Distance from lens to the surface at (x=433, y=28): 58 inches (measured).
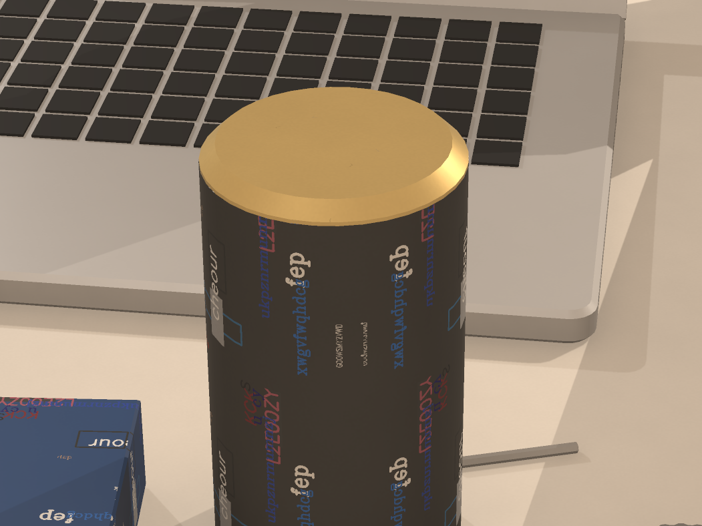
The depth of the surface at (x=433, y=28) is 58 inches.
